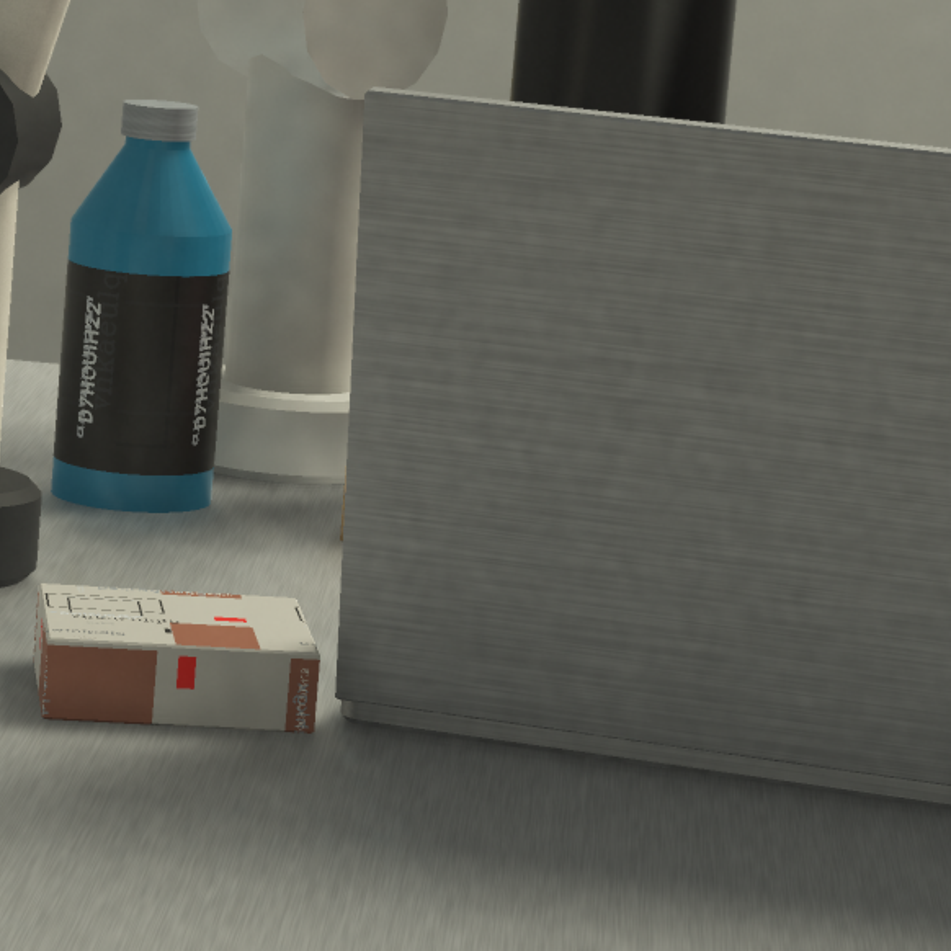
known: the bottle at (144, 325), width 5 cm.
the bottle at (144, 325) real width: 5 cm
